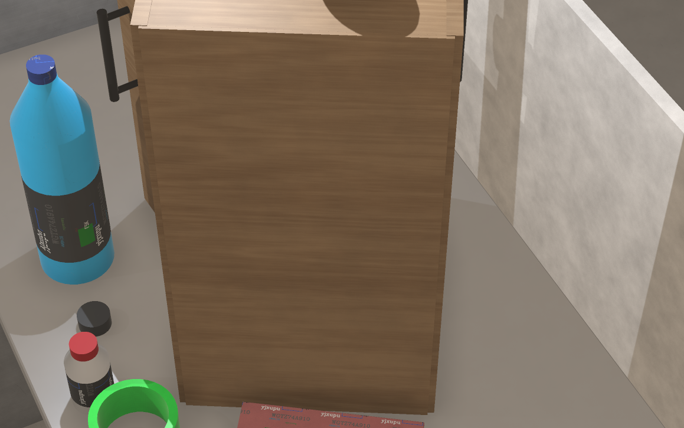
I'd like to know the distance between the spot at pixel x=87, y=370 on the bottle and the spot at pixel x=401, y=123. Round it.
0.5 m
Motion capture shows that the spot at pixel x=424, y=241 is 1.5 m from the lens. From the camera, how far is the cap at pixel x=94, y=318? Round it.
1.8 m
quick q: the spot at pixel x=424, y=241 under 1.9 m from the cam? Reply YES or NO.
YES
